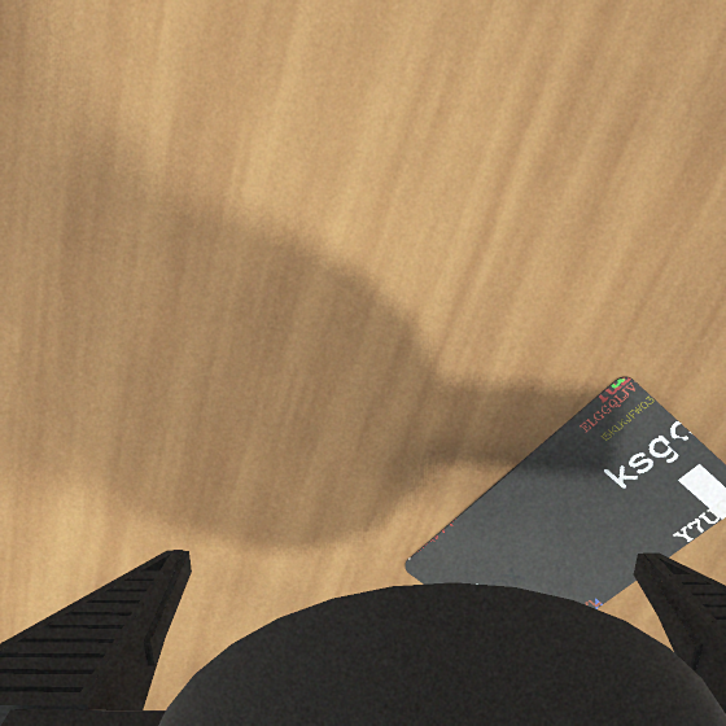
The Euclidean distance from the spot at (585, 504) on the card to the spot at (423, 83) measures 11.9 centimetres.
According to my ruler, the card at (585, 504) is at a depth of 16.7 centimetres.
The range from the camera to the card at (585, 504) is 16.7 centimetres.
